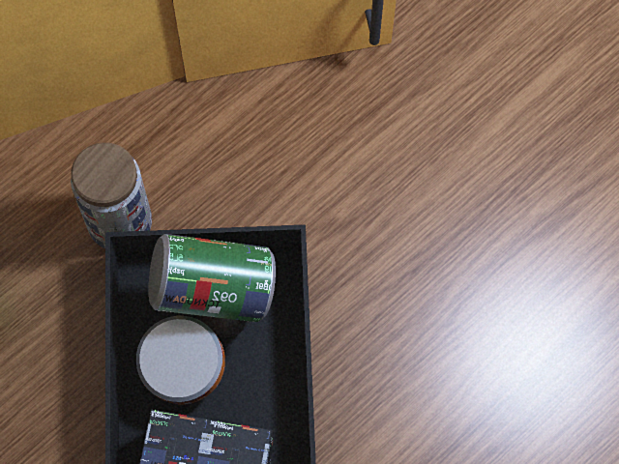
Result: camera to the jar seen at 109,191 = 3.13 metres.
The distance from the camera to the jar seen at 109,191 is 3.13 metres.
